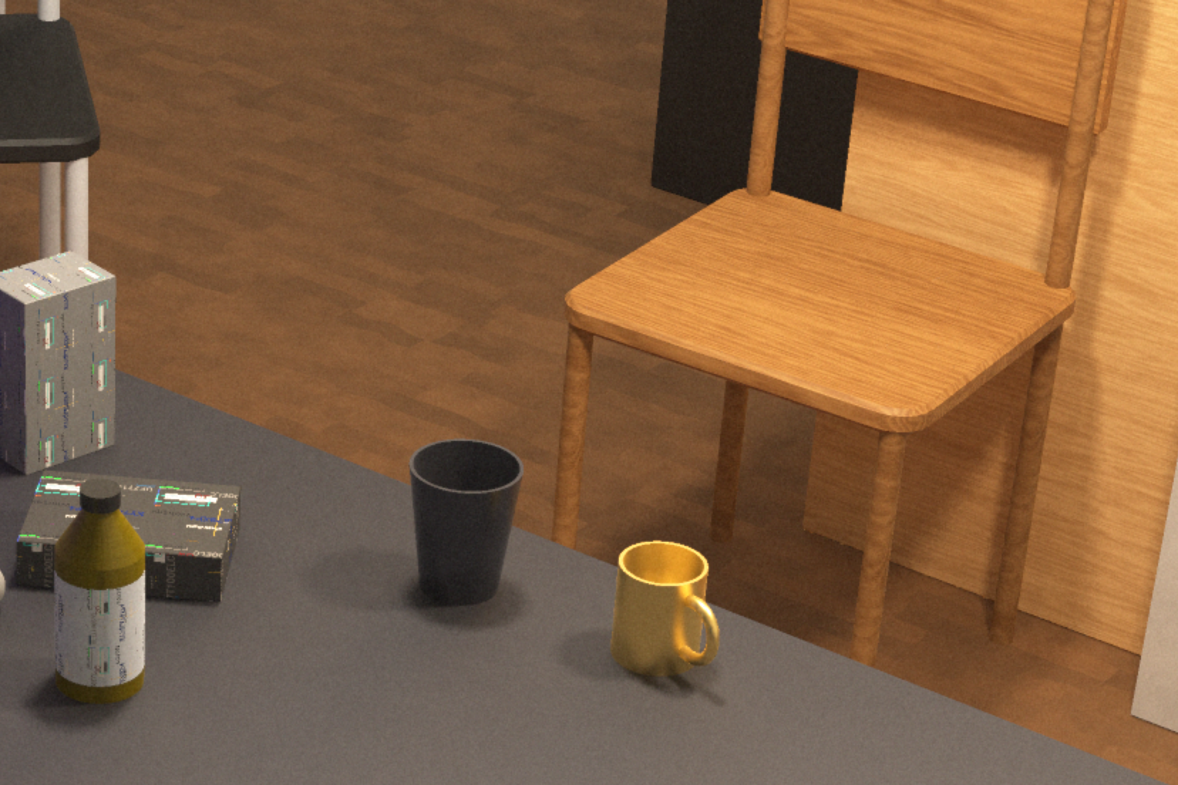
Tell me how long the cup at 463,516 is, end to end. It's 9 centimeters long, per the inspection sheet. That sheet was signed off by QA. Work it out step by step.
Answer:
Actual size ≈ 9.0 cm (from the question)
There's nothing to calculate: the length is 9.0 cm.
